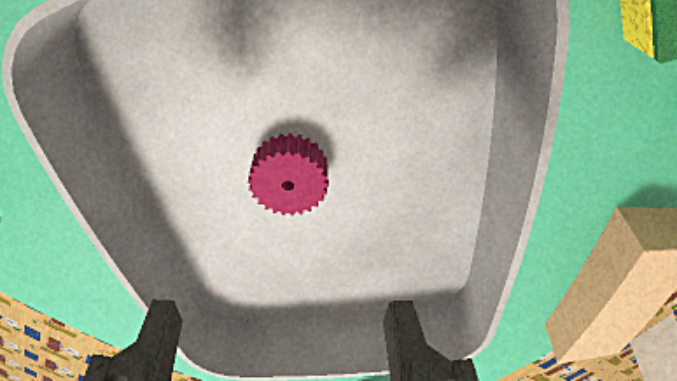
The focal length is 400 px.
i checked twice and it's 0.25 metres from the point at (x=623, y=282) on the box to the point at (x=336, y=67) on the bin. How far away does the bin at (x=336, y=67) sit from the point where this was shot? about 0.188 metres
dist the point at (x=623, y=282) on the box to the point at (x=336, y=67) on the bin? 0.25 metres
